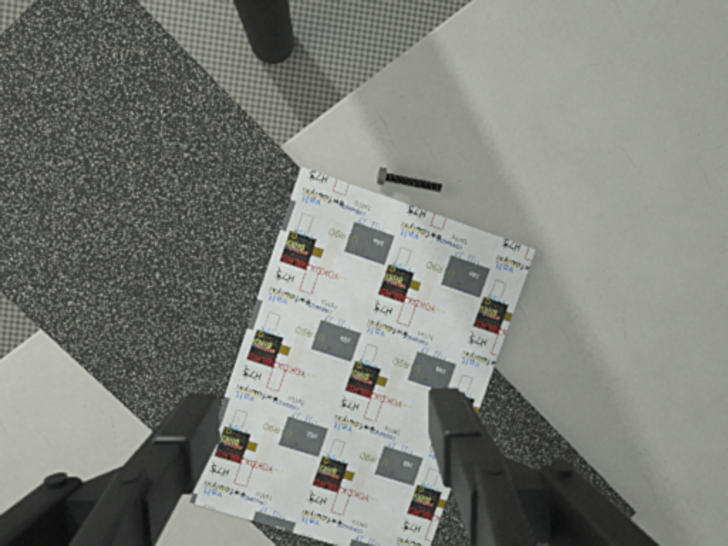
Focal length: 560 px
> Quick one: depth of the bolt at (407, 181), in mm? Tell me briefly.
Estimated at 458 millimeters.
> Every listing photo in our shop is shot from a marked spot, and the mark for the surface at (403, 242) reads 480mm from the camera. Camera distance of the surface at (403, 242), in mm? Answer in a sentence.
I'll go with the given 480 millimeters.
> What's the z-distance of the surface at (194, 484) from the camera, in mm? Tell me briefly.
144 millimeters from the camera.
